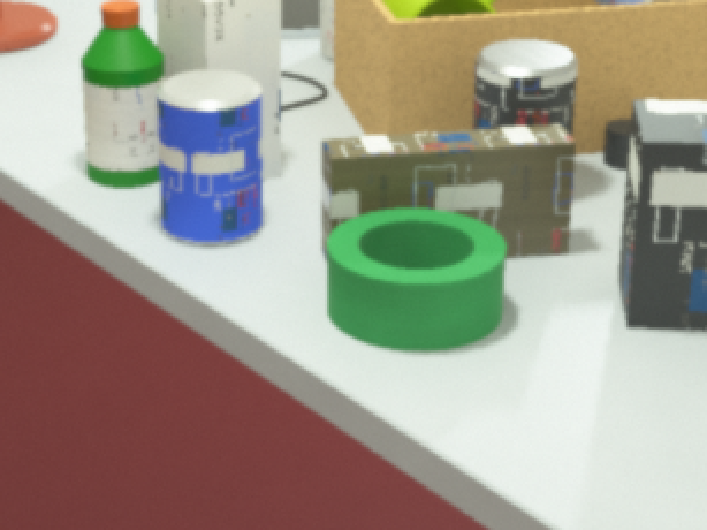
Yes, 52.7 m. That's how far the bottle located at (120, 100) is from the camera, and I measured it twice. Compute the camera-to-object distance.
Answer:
Roughly 52.7 inches. The 52.7 m figure must have the wrong number or unit.
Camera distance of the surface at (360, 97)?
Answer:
58.4 inches
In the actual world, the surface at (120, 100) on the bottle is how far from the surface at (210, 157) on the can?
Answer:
5.1 inches
